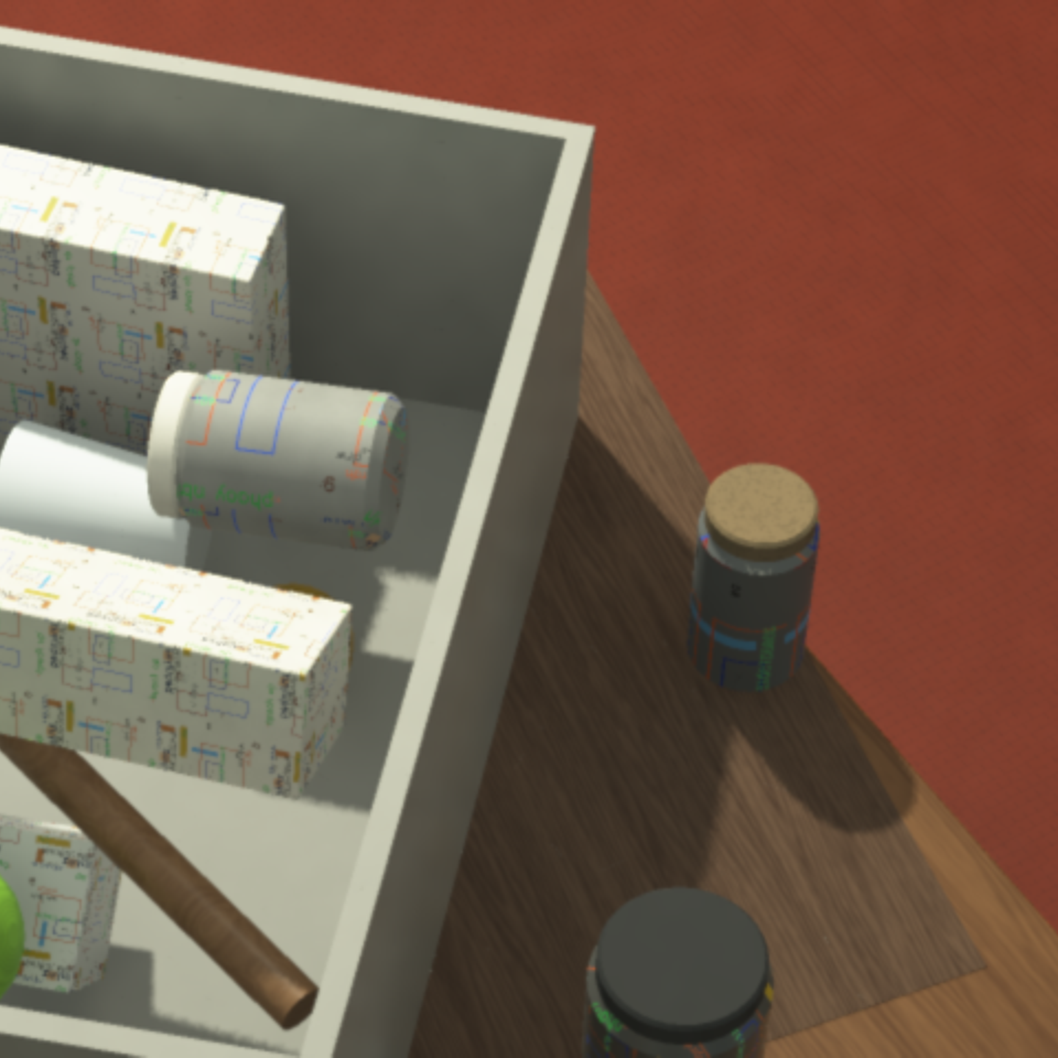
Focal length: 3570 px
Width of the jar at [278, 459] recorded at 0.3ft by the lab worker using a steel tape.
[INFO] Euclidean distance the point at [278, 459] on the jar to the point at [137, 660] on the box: 0.7ft
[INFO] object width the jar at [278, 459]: 0.3ft
